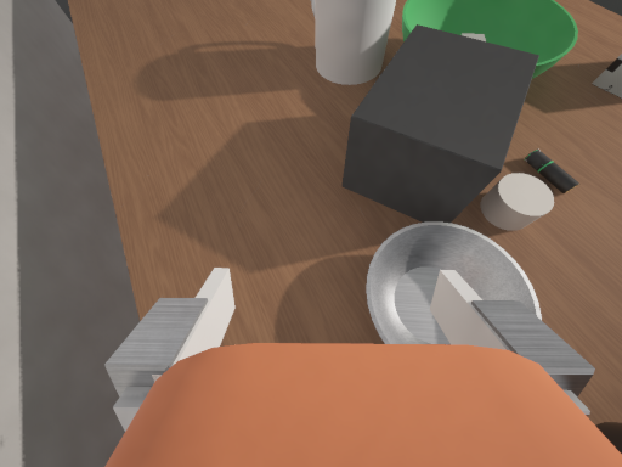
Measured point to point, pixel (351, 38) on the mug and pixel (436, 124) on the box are 0.182 metres apart.
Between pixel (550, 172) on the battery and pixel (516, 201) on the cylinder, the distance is 0.076 metres.
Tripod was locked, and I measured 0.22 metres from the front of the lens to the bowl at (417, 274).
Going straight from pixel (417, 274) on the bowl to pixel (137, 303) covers 0.243 metres.
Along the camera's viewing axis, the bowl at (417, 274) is 0.22 metres out.
